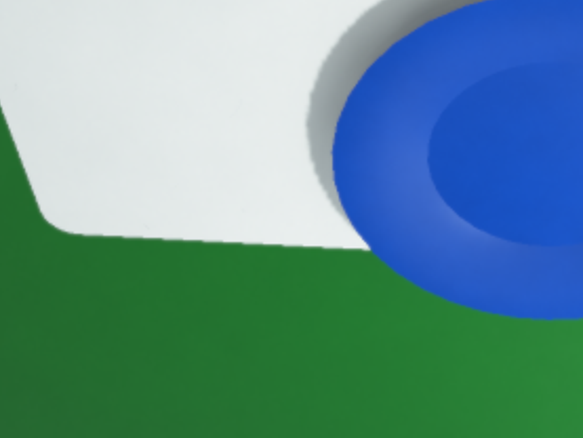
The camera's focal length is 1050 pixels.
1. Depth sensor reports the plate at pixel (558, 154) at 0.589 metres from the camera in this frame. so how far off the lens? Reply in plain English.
The depth is 0.589 metres.
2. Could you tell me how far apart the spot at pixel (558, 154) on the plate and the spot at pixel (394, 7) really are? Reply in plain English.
I get 0.131 metres.
